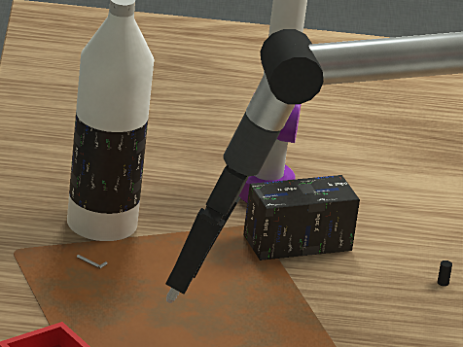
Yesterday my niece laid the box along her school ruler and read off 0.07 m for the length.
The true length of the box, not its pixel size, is 0.07 m.
